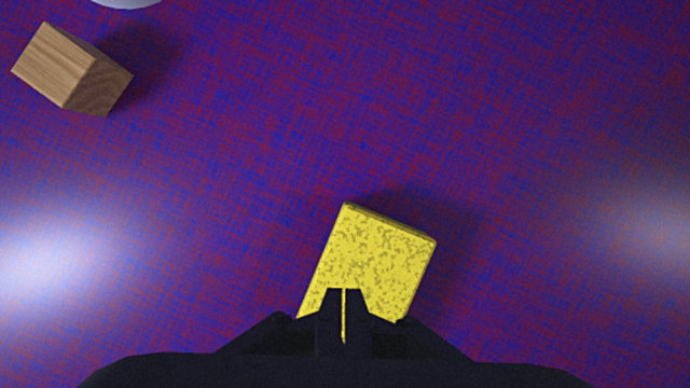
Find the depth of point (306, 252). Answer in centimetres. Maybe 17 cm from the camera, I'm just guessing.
21 cm
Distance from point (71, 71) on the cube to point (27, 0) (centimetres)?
8 cm
